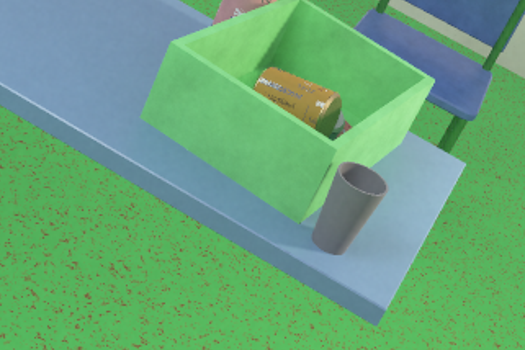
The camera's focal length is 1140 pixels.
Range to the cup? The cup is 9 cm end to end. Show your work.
Real span = 9.0 cm (your figure)
Opposite edges: (327, 250), (368, 167)
Apparent span = √((368 − 327)² + (250 − 167)²) = 93 px
Depth = focal length × real span ÷ apparent span = 1140 × 9.0 ÷ 93 = 110.3 cm
